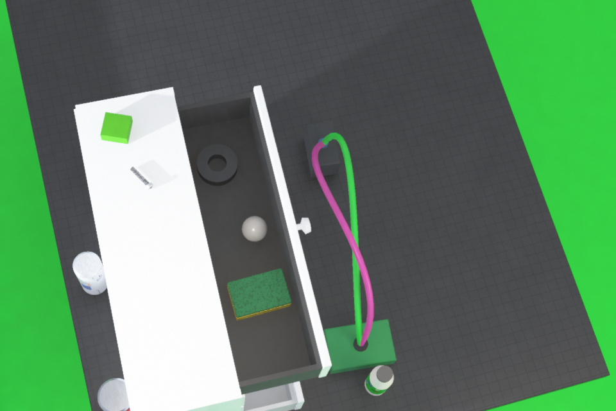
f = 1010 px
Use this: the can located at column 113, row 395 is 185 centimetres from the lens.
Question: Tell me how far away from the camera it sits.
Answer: The depth is 185 centimetres.

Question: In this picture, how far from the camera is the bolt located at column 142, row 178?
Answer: That's 161 centimetres.

